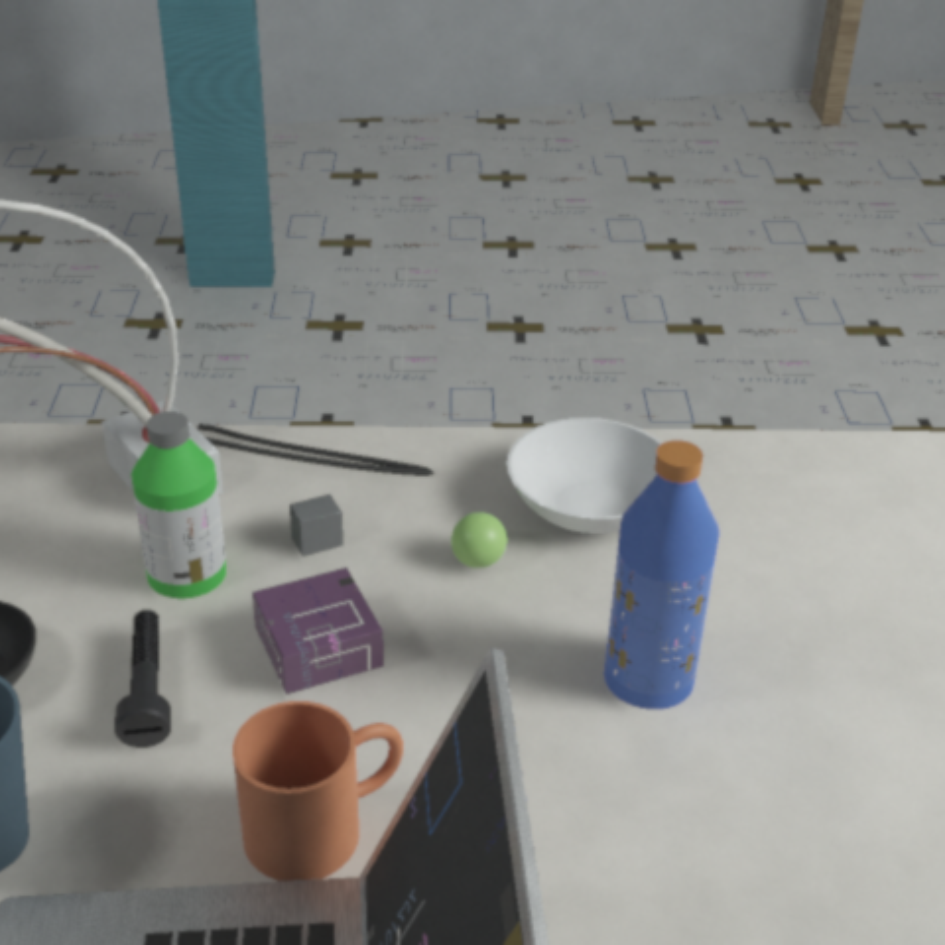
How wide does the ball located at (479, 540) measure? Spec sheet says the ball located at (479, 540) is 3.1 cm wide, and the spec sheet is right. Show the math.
Real span ≈ 3.1 cm (from the question)
There's nothing to calculate: the width is 3.1 cm.
